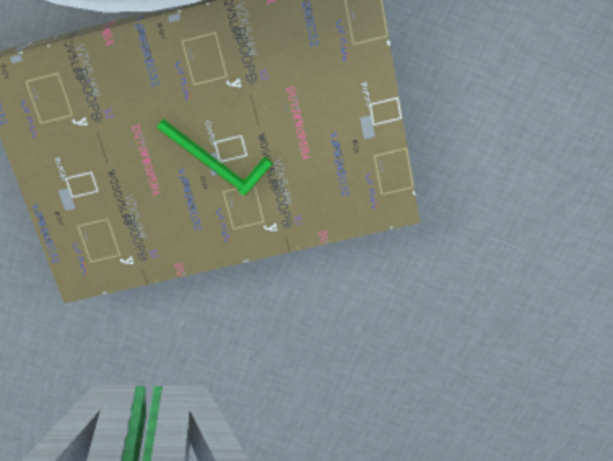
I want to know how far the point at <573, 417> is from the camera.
The depth is 48.7 centimeters.
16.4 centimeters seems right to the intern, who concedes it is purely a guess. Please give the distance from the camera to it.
Roughly 48.7 centimeters.
